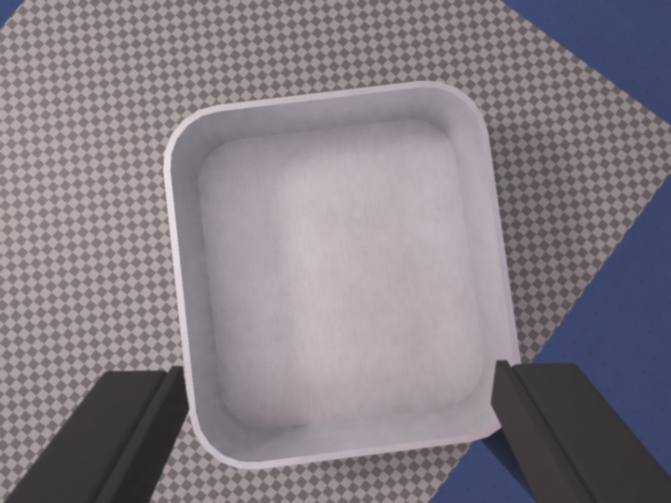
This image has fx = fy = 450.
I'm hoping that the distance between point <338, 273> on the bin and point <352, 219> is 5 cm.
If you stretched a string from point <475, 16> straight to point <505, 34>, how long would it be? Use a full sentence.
The straight-line distance between point <475, 16> and point <505, 34> is 3.9 cm.

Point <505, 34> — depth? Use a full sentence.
The depth of point <505, 34> is 49.5 cm.

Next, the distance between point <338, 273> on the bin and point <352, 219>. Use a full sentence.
The straight-line distance between point <338, 273> on the bin and point <352, 219> is 6 cm.

